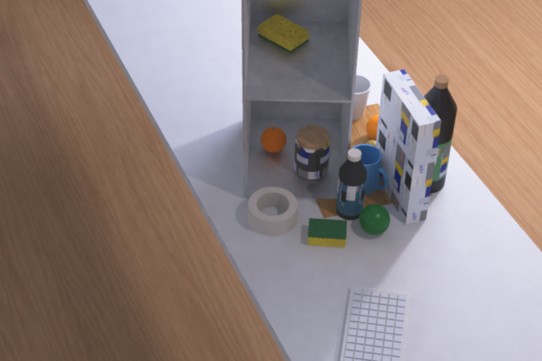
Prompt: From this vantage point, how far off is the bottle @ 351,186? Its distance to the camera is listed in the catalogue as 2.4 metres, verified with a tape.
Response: 2.4 metres

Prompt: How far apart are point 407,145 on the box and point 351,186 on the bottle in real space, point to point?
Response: ~0.16 metres

